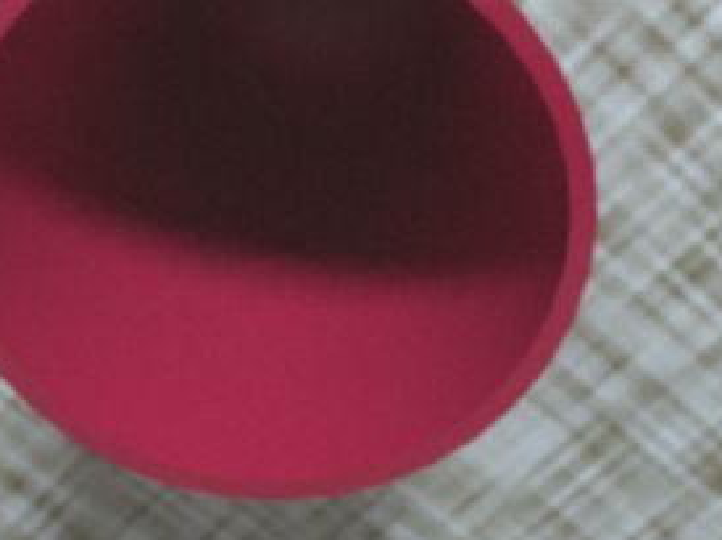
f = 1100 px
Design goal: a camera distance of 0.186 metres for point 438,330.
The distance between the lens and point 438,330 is 0.153 metres.
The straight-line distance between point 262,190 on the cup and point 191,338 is 0.044 metres.
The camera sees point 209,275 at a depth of 0.172 metres.
